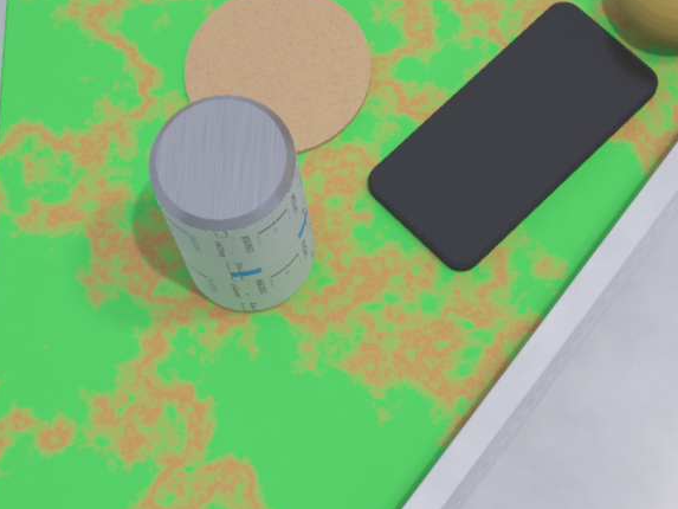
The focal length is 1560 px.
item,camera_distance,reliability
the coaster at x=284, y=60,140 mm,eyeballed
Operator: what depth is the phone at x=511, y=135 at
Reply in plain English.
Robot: The distance between the lens and the phone at x=511, y=135 is 809 mm.
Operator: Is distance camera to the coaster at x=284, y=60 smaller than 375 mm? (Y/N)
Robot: N
